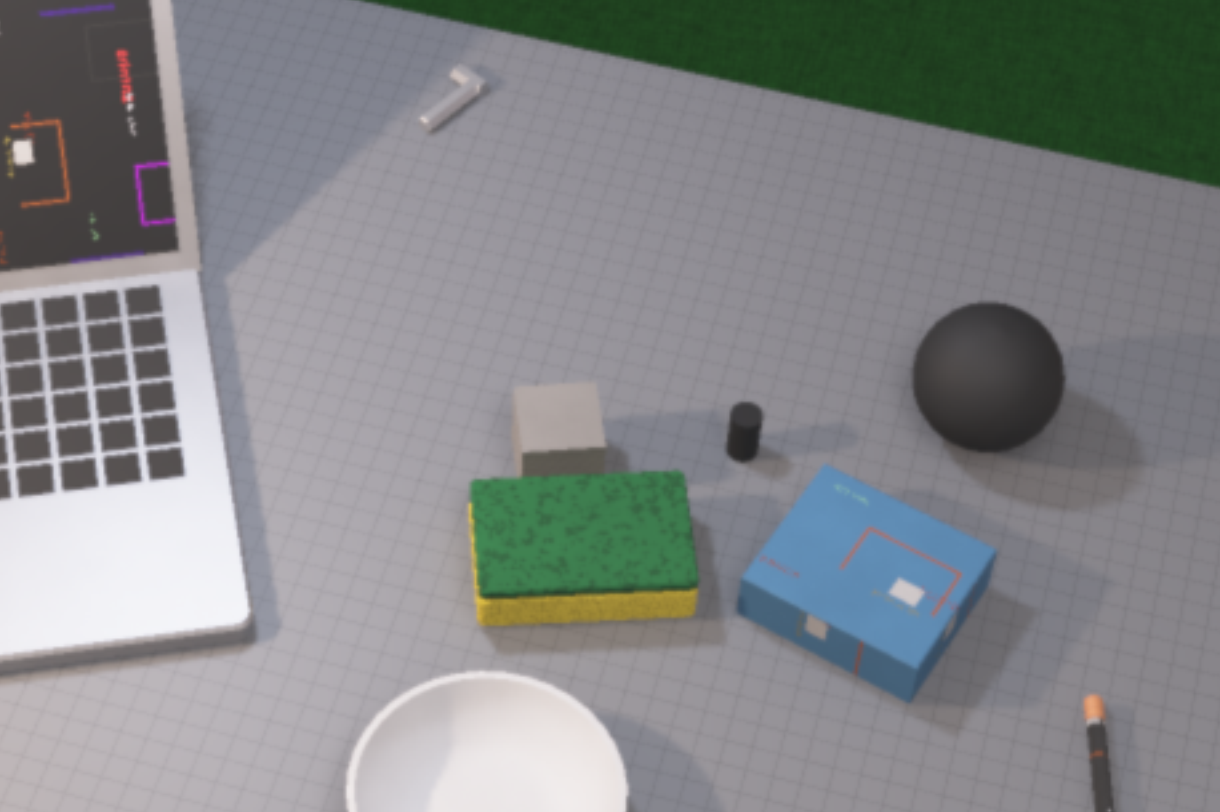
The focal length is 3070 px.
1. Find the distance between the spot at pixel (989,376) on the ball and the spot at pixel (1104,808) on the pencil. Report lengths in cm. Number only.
19
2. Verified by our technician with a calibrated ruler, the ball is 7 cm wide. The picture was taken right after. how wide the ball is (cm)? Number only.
7
